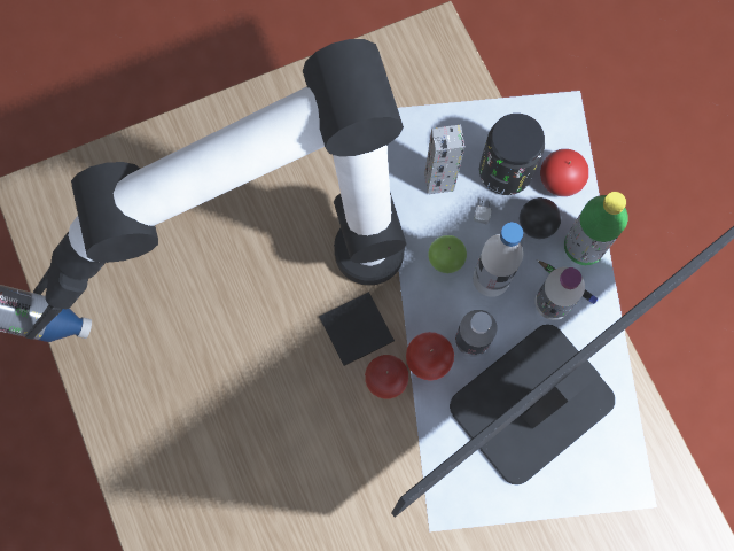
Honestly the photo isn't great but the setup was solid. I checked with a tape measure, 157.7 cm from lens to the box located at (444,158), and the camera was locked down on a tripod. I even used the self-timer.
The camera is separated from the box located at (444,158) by 157.7 cm.
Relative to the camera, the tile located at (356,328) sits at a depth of 165.1 cm.
